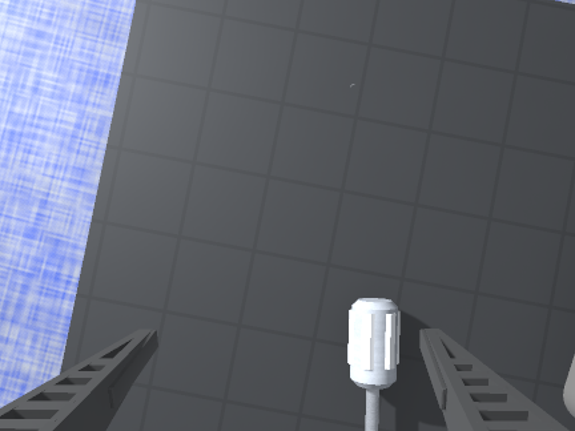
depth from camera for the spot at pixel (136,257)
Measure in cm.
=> 25
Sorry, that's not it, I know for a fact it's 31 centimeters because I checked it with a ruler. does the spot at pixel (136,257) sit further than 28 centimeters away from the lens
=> Yes.
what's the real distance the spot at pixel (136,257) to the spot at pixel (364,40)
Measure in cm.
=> 20
